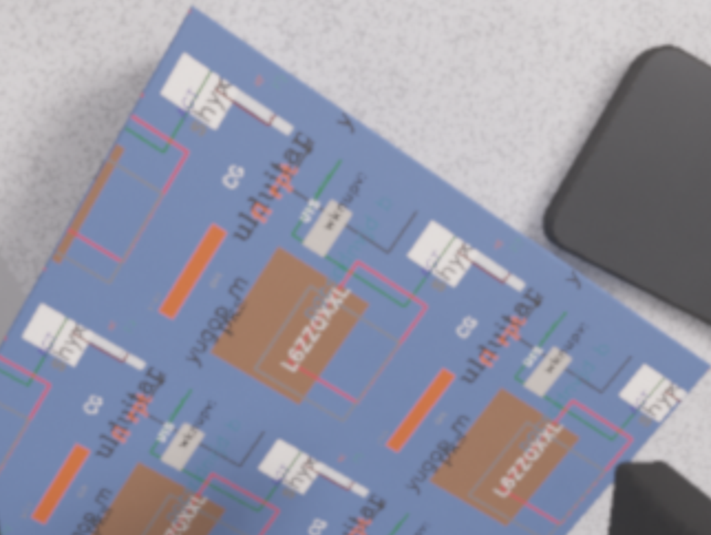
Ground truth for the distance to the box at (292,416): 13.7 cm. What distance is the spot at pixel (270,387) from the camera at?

Roughly 13.5 cm

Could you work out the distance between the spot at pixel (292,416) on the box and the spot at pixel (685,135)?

Roughly 11.1 cm

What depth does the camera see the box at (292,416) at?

13.7 cm

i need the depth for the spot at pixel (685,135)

Roughly 16.8 cm

